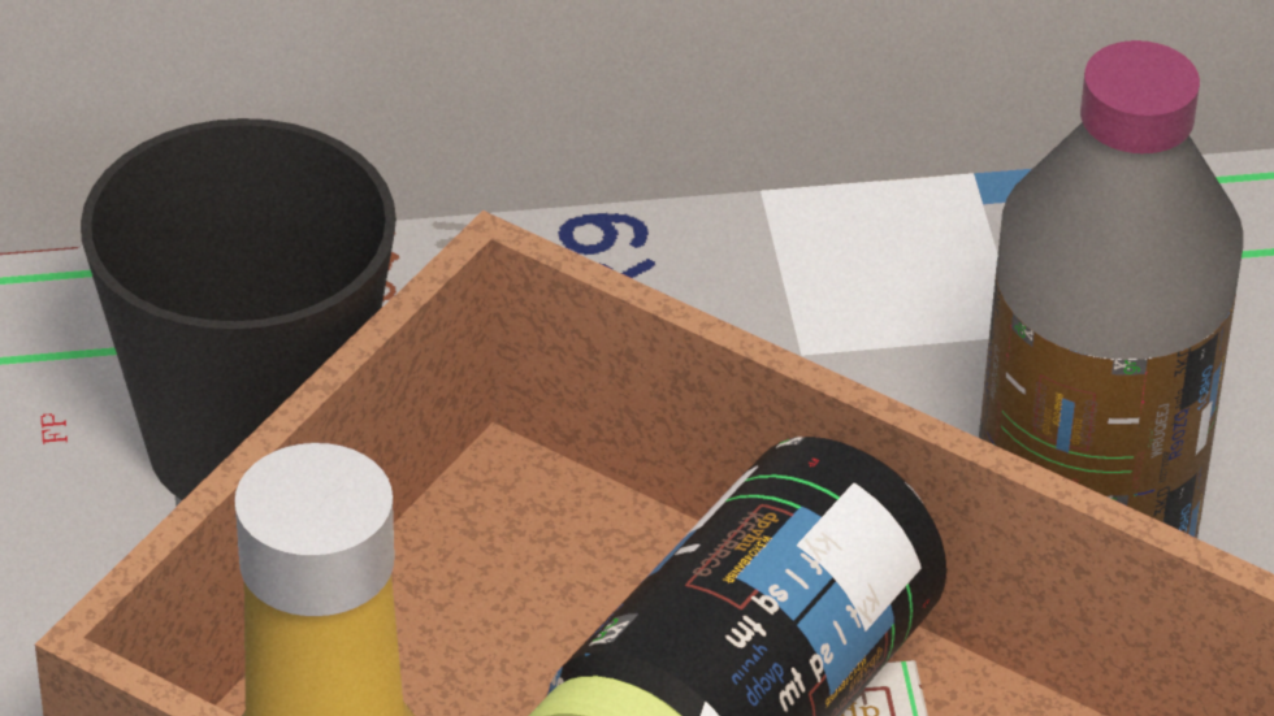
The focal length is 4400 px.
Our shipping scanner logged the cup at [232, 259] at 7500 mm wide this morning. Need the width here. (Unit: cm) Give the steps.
7500 mm can't be right, so I'll go by the picture.
Distance from the camera ≈ 122.7 cm
Edges: (118, 359), (342, 142)
Size in the image = √((342 − 118)² + (359 − 142)²) = 312 px
True size = distance from the camera × size in the image ÷ focal length = 122.7 × 312 ÷ 4400 = 8.7 cm
